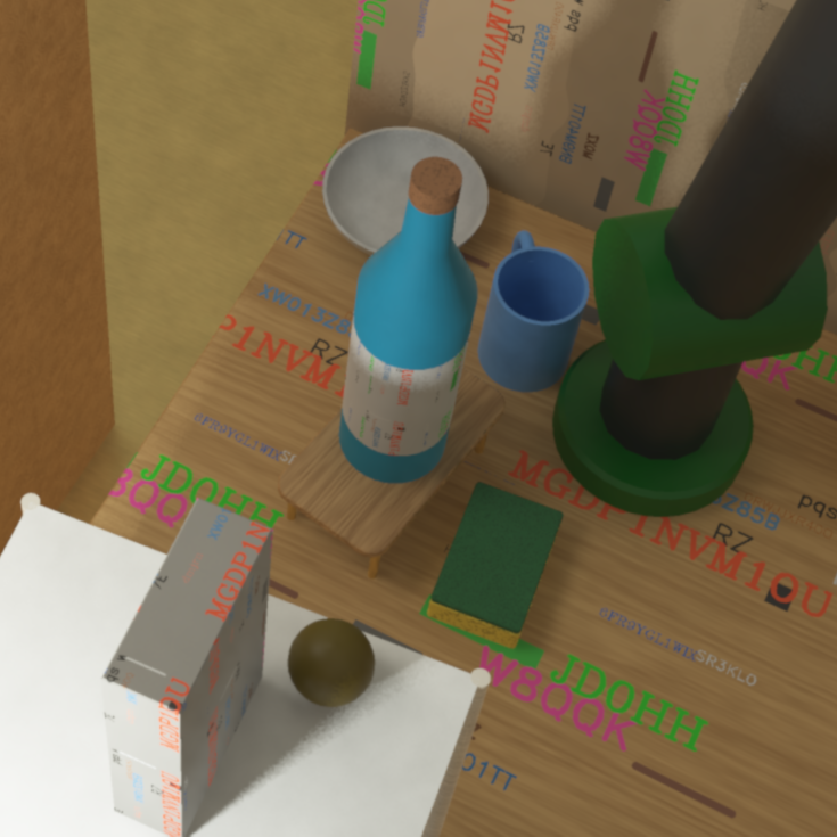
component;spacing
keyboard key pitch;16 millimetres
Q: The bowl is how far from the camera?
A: 1561 millimetres
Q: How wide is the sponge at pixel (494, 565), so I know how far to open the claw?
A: 65 millimetres
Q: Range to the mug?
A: 1464 millimetres
